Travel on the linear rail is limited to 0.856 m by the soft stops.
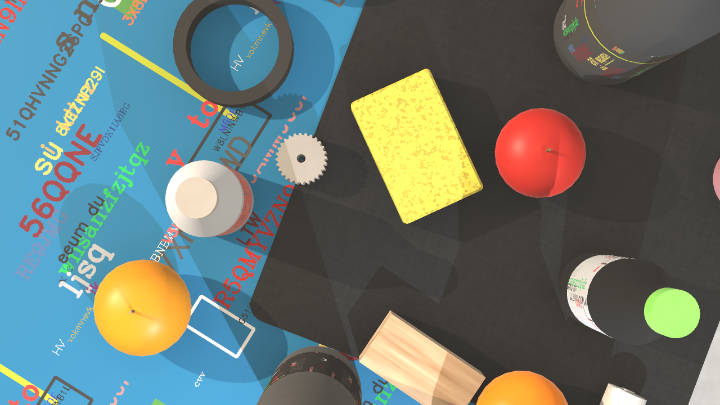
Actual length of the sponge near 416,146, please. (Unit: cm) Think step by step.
Distance: about 85.7 cm
Edge pixels: (388, 85), (444, 206)
Apparent size = sqrt((444 - 388)^2 + (206 - 85)^2) = 133 px
Focal length: about 1070 px
Actual size = distance * apparent size / focal length = 85.7 * 133 / 1070 = 10.7 cm
